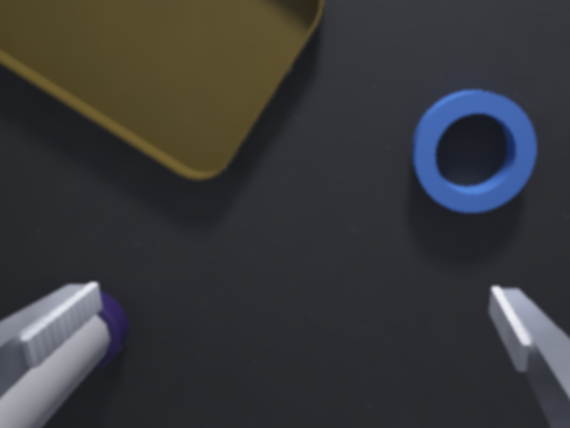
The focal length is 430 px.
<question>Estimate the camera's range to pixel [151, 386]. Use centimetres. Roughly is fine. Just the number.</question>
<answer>53</answer>
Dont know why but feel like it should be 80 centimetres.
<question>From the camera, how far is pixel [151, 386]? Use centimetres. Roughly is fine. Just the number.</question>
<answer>53</answer>
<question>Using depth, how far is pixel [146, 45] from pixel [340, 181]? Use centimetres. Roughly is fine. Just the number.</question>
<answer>21</answer>
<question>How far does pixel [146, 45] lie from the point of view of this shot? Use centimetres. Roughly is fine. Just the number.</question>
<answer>41</answer>
